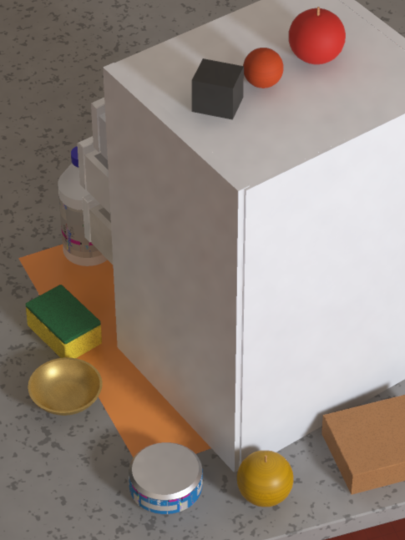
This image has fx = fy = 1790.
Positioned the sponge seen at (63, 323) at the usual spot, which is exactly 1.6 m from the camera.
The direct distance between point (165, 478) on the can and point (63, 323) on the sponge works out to 0.2 m.
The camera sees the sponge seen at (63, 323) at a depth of 1.6 m.
